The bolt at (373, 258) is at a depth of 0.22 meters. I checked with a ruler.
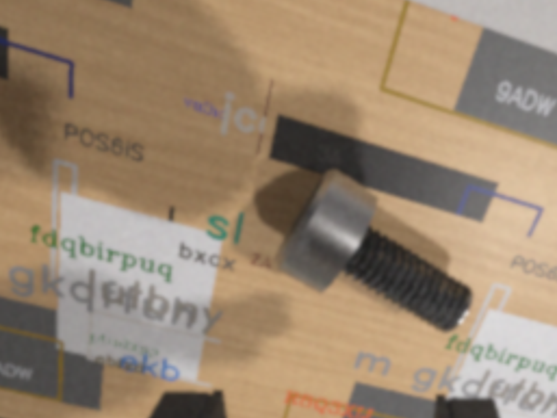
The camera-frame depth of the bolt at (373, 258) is 0.22 meters.
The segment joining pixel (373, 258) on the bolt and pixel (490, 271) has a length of 0.08 meters.
